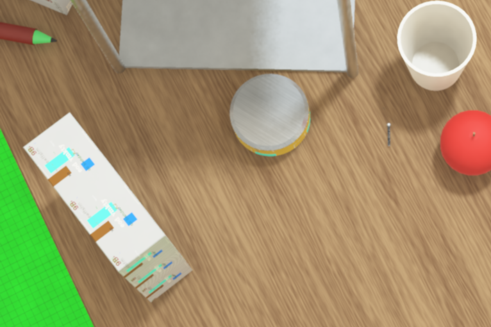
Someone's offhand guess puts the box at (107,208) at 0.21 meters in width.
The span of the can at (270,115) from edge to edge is 0.08 meters.
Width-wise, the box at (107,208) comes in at 0.06 meters.
